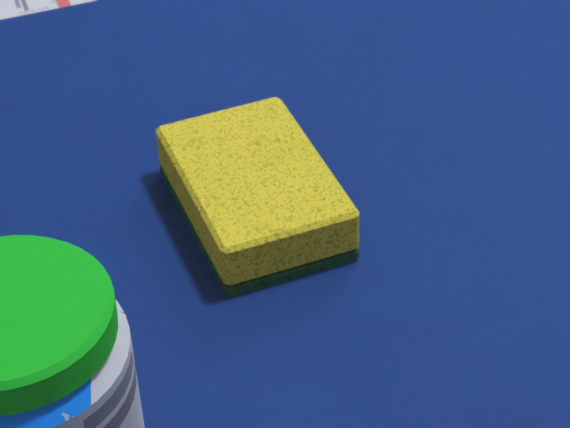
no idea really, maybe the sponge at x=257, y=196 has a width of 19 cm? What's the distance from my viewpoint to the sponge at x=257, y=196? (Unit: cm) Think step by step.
Physical span ≈ 7.2 cm
Edges: (183, 215), (331, 172)
Span in the image = √((331 − 183)² + (215 − 172)²) = 154 px
Focal length ≈ 1300 px
Distance = focal length × physical span / span in the image = 1300 × 7.2 / 154 = 60.8 cm
